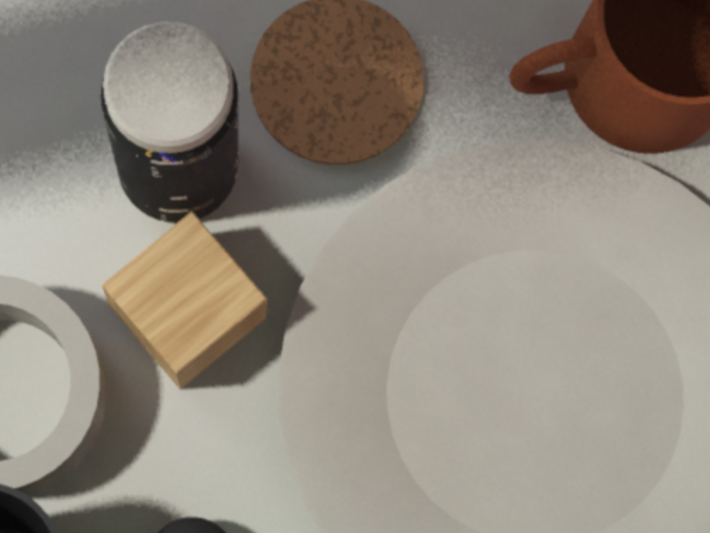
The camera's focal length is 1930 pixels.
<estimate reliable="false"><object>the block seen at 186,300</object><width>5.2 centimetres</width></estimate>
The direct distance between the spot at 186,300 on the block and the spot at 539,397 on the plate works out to 18.5 centimetres.
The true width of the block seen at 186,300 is 5.8 centimetres.
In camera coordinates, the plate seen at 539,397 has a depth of 95.2 centimetres.
